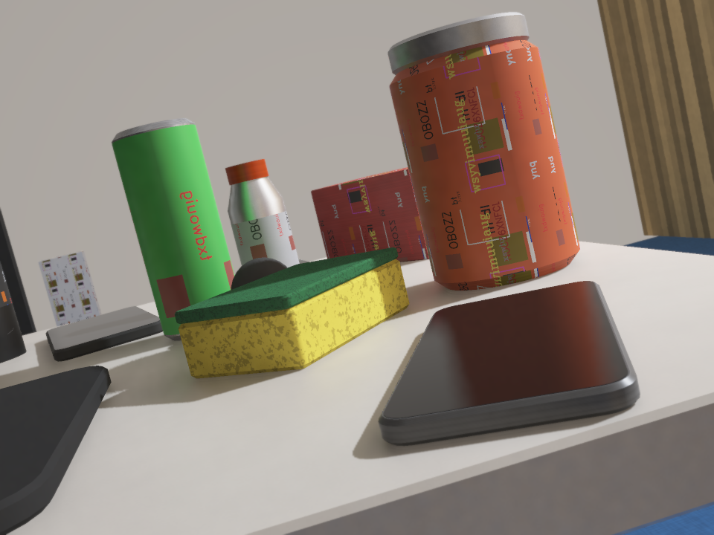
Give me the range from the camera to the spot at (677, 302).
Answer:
31.8 centimetres.
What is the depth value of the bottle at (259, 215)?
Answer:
59.5 centimetres.
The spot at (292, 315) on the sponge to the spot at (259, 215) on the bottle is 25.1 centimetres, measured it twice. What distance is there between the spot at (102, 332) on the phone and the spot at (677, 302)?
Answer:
40.8 centimetres.
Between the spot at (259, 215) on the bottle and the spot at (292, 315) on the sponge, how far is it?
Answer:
25.1 centimetres.
